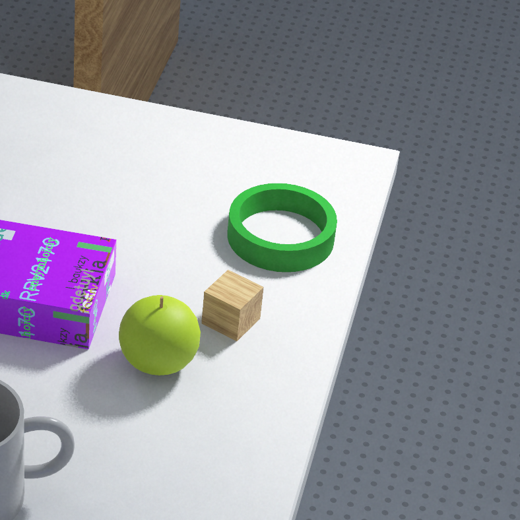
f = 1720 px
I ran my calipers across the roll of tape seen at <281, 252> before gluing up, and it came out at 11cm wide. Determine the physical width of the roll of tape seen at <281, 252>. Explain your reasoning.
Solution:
True size = 11.0 cm (from the question)
There's nothing to calculate: the width is 11.0 cm.
